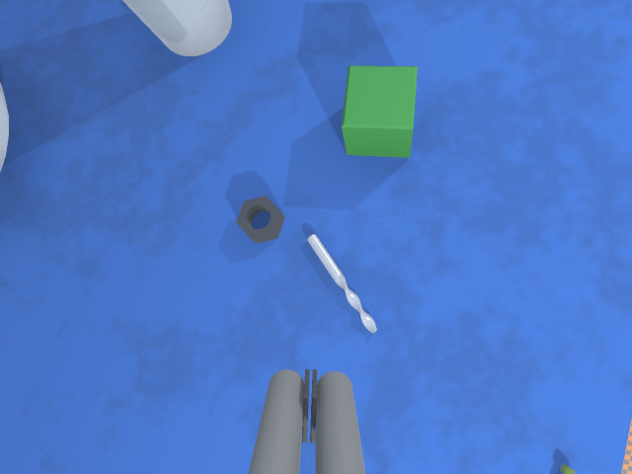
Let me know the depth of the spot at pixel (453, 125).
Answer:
~30.3 centimetres
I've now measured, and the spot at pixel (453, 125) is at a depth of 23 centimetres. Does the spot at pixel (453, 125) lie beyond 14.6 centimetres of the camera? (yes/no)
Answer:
yes
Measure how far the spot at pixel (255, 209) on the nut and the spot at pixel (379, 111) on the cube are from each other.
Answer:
~7.6 centimetres
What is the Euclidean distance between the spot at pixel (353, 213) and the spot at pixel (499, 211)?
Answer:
~6.8 centimetres
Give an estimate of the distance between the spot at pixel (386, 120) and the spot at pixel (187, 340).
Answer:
~13.9 centimetres
